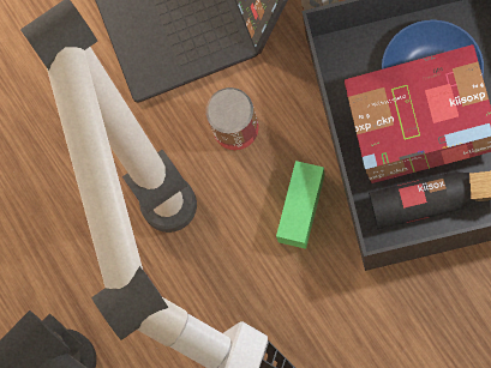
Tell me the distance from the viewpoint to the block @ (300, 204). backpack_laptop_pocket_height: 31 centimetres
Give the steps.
Physical size: about 13.0 cm
Edges: (290, 245), (310, 165)
Size in pixels = sqrt((310 - 290)^2 + (245 - 165)^2) = 82 px
Focal length: about 1570 px
Distance from the camera = focal length * physical size / size in pixels = 1570 * 13.0 / 82 = 248.9 cm
